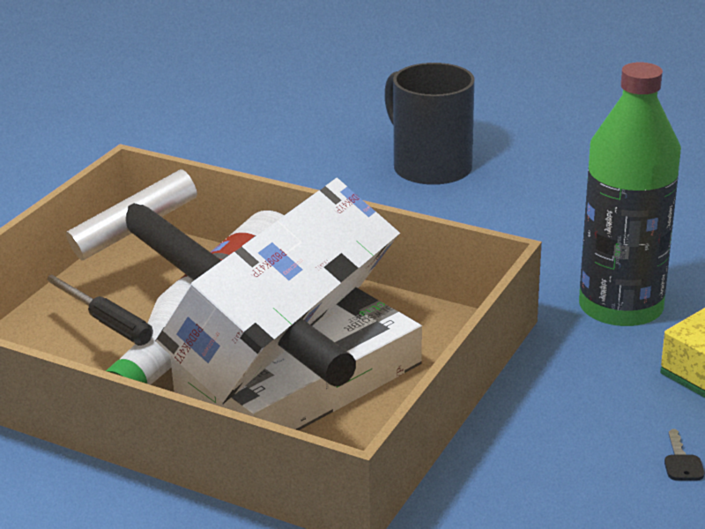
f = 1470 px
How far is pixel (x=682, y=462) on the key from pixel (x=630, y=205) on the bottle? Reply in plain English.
Measured in 3D, the distance from pixel (x=682, y=462) on the key to pixel (x=630, y=205) on the bottle is 20.7 centimeters.
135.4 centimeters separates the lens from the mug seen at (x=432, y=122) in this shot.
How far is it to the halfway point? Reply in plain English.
It works out to 67.7 centimeters.
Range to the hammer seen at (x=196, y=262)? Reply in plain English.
Seen from the camera, the hammer seen at (x=196, y=262) lies at a depth of 110.9 centimeters.
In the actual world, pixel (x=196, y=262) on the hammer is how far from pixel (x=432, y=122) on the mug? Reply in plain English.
Taking depth into account, pixel (x=196, y=262) on the hammer and pixel (x=432, y=122) on the mug are 33.7 centimeters apart.
